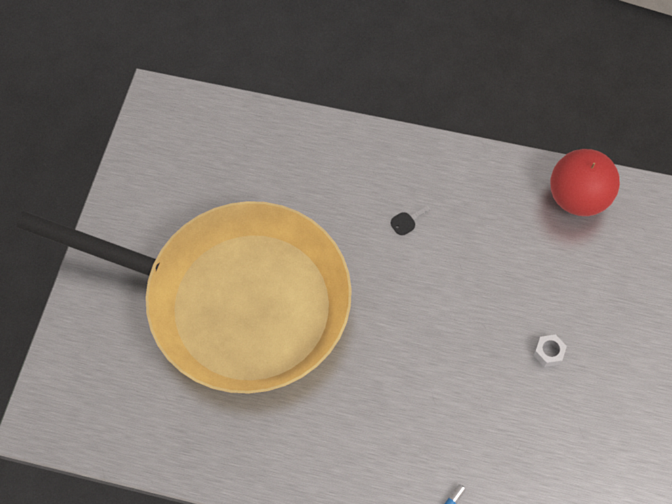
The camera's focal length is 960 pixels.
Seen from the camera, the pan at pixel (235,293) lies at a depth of 116.6 cm.
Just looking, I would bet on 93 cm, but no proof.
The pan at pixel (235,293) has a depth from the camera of 116.6 cm.
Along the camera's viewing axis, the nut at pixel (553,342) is 113.2 cm out.
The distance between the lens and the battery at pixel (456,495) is 106.1 cm.
